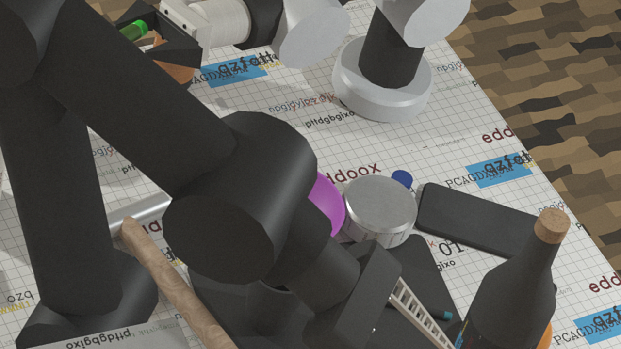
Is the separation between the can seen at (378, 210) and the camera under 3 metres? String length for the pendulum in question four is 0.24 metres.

yes

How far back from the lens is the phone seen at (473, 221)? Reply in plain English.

That's 2.15 metres.

